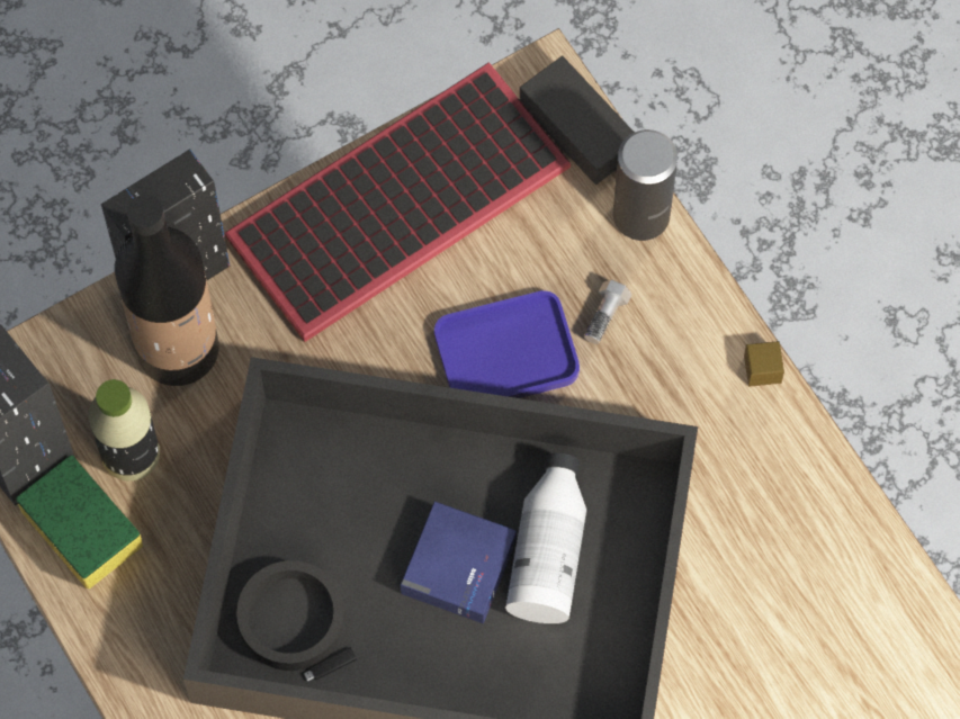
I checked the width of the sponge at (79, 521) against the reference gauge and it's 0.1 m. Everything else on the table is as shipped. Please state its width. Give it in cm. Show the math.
True size: about 10.0 cm (from the question)
There's nothing to calculate: the width is 10.0 cm.
